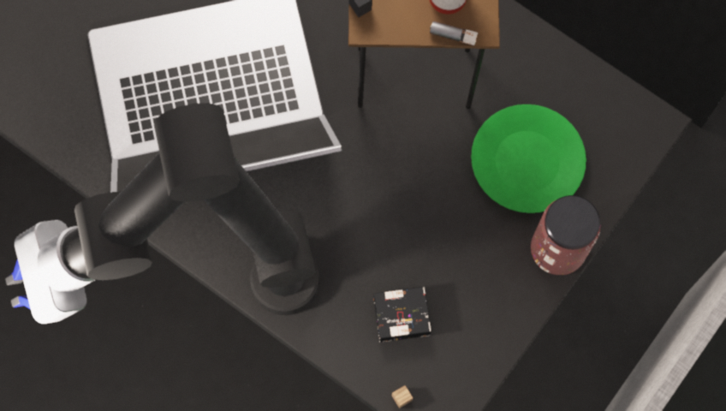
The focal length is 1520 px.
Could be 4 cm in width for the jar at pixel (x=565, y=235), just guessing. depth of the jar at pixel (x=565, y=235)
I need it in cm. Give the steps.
Actual size ≈ 8.3 cm
Endpoints: (539, 222), (591, 248)
Size in the image = √((591 - 539)² + (248 - 222)²) = 58 px
Distance = focal length · actual size / size in the image = 1520 · 8.3 / 58 = 217.5 cm
